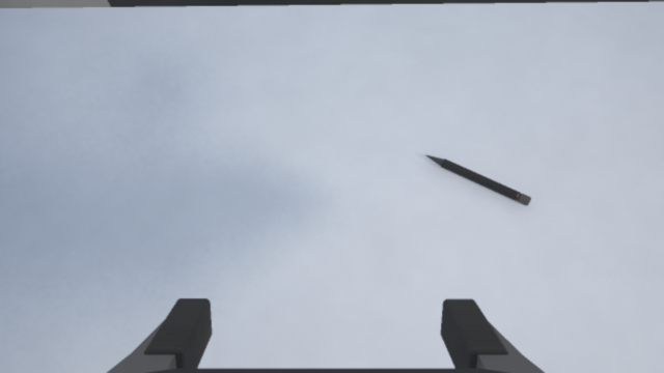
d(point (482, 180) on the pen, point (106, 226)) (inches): 11.9
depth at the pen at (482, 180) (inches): 13.9
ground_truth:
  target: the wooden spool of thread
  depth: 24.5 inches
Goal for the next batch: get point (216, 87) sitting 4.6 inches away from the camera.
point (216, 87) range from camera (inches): 17
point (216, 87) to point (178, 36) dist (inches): 3.5
